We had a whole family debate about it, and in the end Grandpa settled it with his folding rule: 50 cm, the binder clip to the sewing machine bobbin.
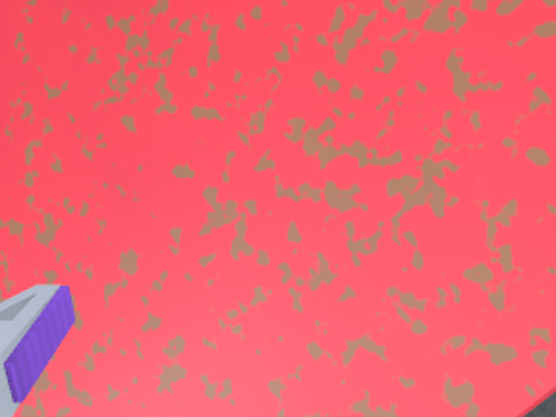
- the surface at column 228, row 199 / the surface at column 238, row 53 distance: 7 cm
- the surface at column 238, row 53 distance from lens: 26 cm
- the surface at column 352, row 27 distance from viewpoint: 23 cm
